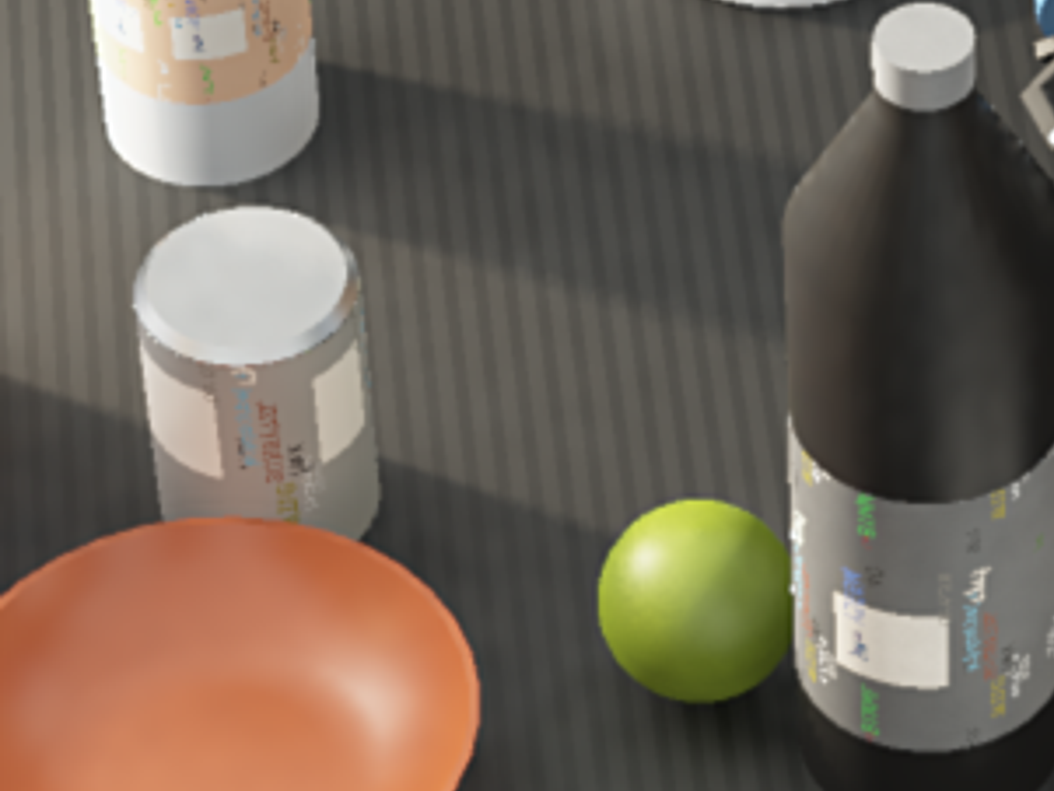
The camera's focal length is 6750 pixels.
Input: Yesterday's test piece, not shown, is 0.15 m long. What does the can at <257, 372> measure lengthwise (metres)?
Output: about 0.1 m
